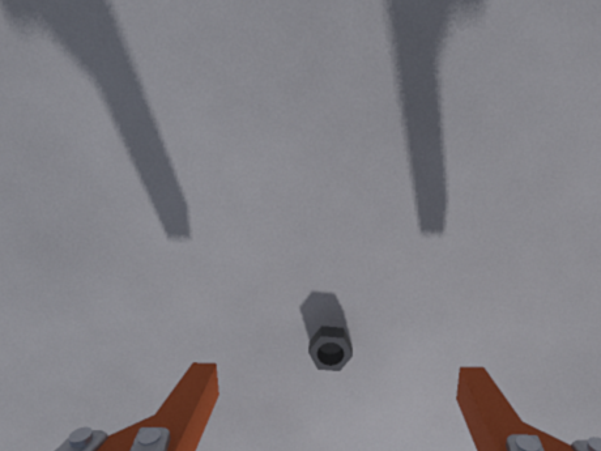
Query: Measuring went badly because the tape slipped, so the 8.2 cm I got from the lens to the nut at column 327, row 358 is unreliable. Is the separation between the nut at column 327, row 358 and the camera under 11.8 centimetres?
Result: no
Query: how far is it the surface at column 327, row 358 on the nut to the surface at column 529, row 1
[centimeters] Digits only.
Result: 11.9
